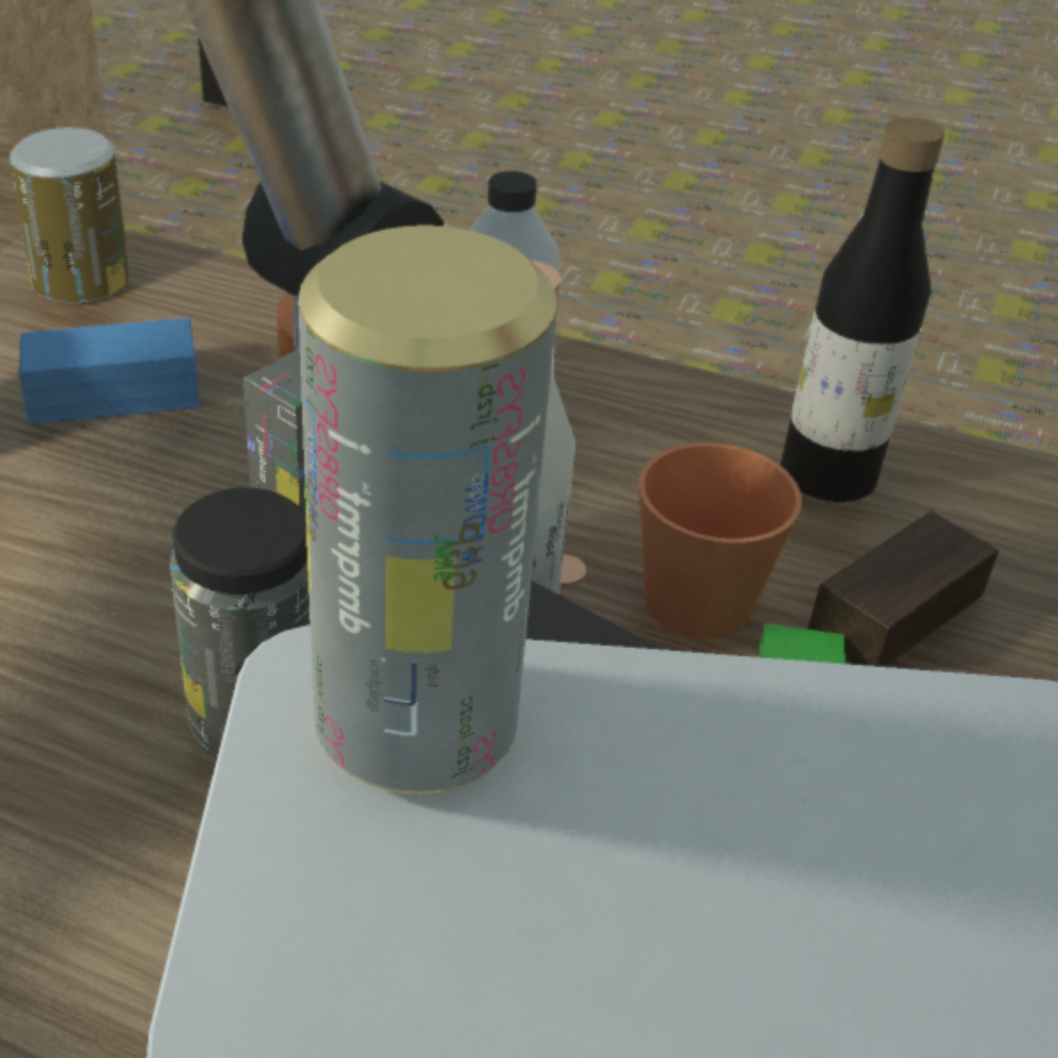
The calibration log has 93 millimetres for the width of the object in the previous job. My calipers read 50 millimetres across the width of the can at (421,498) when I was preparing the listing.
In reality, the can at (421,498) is 50 millimetres wide.
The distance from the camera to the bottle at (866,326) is 819 millimetres.
